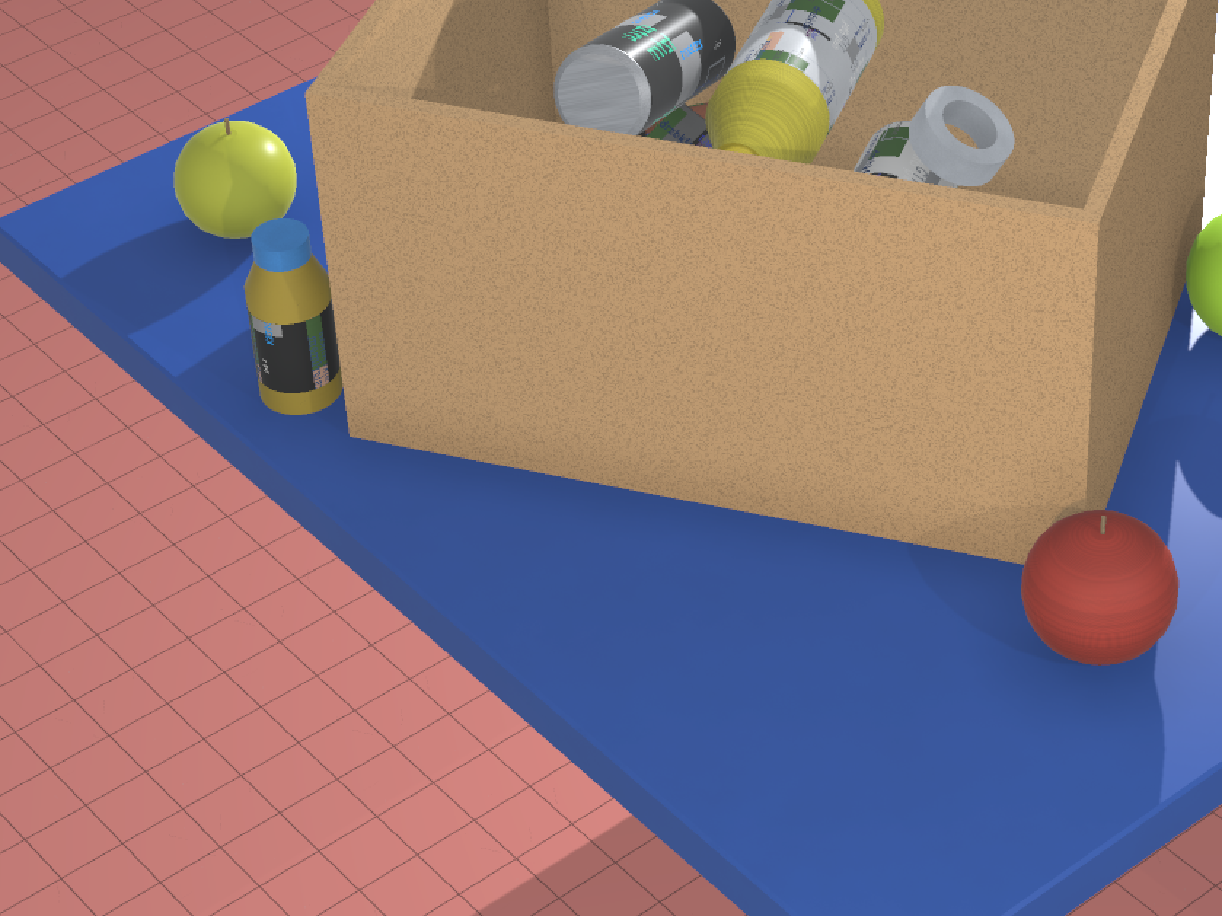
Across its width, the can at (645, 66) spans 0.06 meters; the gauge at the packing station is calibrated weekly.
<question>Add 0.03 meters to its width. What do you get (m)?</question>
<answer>0.09</answer>
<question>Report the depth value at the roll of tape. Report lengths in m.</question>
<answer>1.97</answer>
